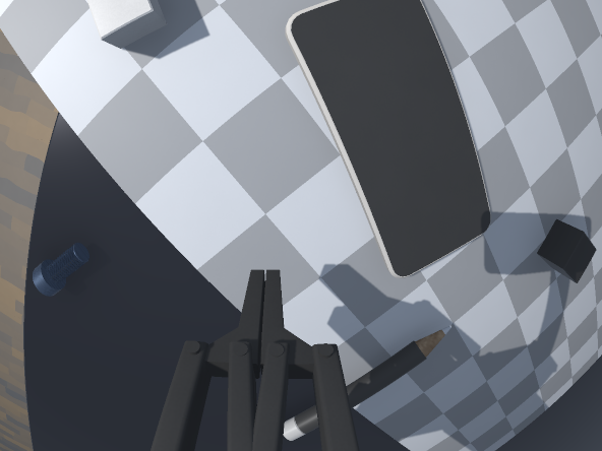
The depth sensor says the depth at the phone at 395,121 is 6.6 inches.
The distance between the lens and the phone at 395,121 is 6.6 inches.
